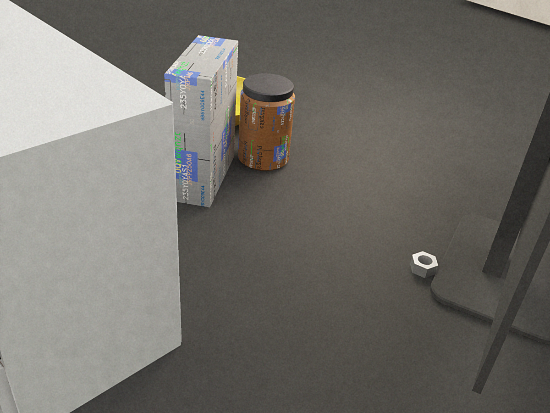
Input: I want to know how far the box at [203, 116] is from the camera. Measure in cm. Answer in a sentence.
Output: The box at [203, 116] sits about 79.3 cm away.
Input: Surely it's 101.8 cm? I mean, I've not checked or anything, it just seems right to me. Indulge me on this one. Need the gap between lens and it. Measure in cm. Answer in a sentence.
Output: It's about 79.3 cm away.
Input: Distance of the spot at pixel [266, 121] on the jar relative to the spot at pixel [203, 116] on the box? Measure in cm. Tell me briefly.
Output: Roughly 15.1 cm in a straight line.
